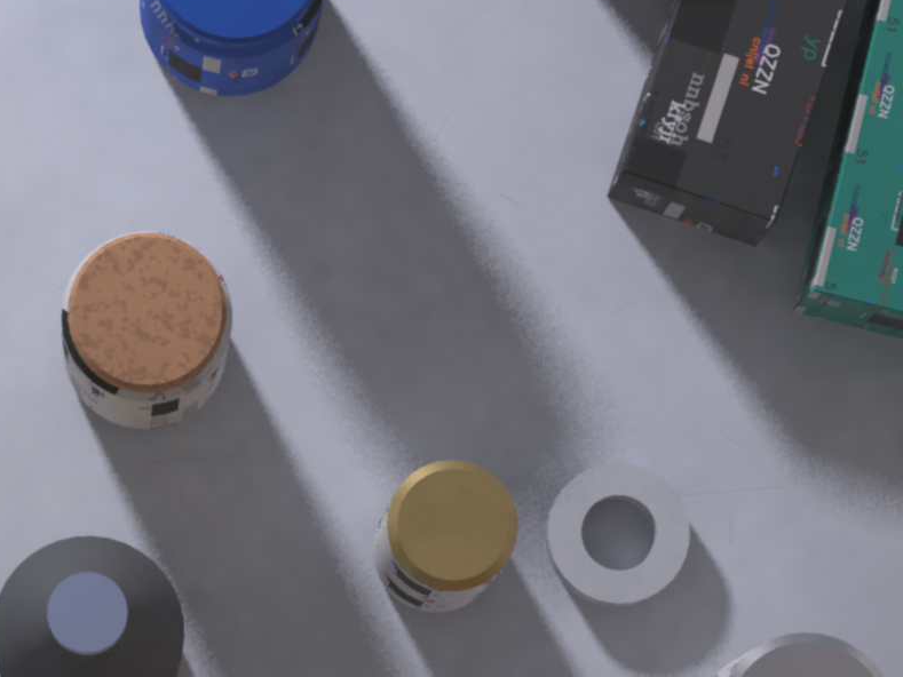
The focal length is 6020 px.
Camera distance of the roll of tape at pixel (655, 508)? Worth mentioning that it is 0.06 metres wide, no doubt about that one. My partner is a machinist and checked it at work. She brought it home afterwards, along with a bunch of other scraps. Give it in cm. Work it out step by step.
Physical span = 6.0 cm (your figure)
Edge pixels: (566, 585), (667, 484)
Span in pixels = √((667 - 566)² + (585 - 484)²) = 143 px
Distance from the camera = focal length · physical span / span in pixels = 6020 · 6.0 / 143 = 252.6 cm
